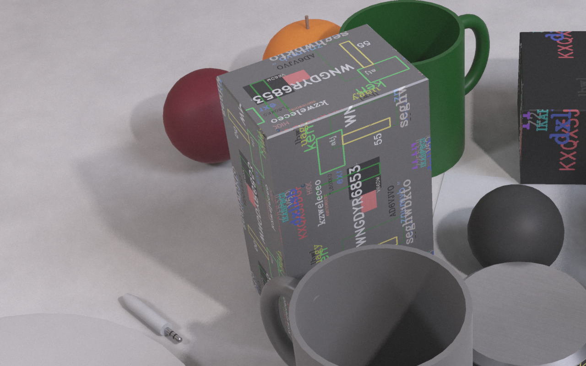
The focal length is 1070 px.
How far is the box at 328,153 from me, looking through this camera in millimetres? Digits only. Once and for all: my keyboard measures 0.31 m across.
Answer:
543
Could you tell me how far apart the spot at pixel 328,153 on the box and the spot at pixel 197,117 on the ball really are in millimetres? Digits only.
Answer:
201
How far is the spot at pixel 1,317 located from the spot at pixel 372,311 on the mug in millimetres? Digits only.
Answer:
235
